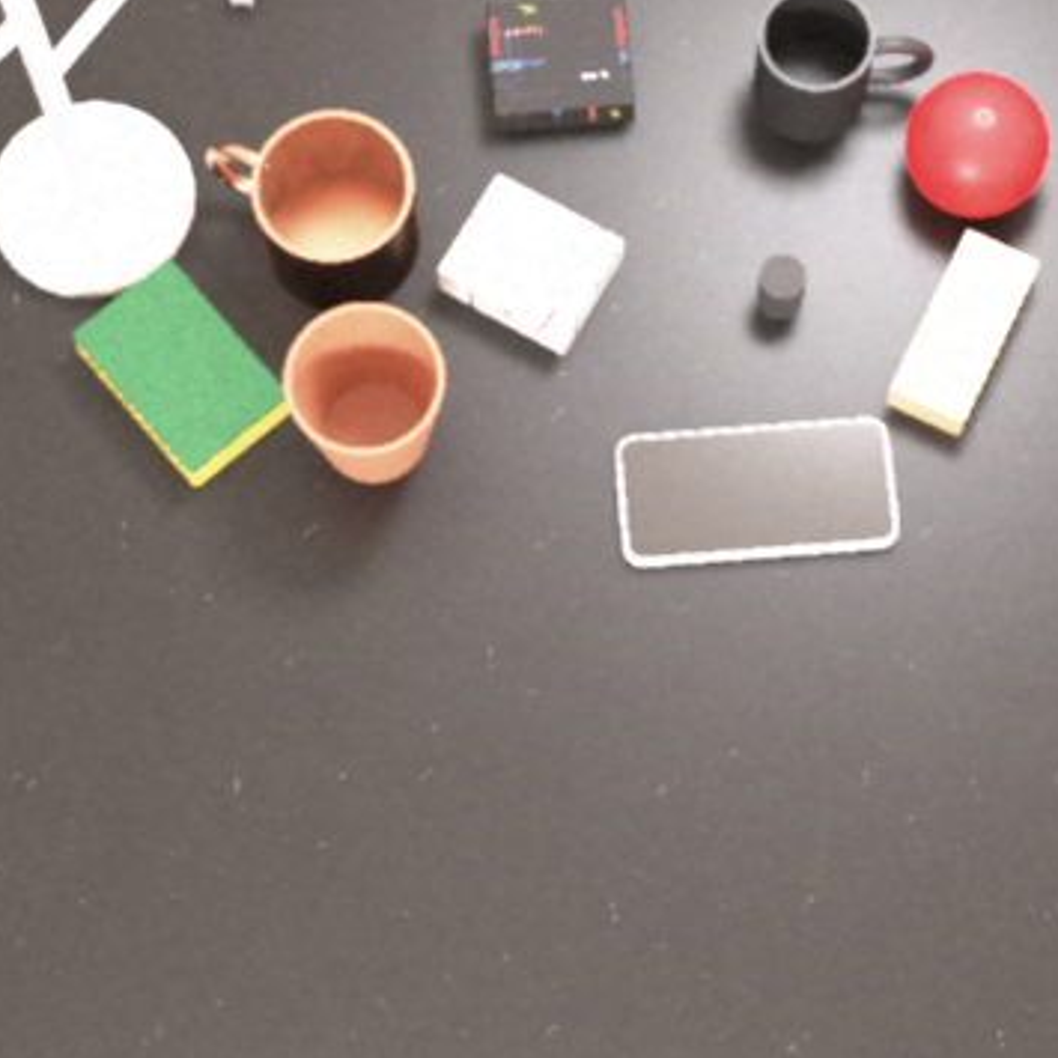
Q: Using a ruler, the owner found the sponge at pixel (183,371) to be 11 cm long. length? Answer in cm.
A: The span of the sponge at pixel (183,371) along its longest direction is 11 cm.
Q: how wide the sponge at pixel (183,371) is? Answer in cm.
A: The span of the sponge at pixel (183,371) from edge to edge is 7 cm.
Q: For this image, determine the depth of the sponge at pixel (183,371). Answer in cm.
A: The range from the camera to the sponge at pixel (183,371) is 187 cm.
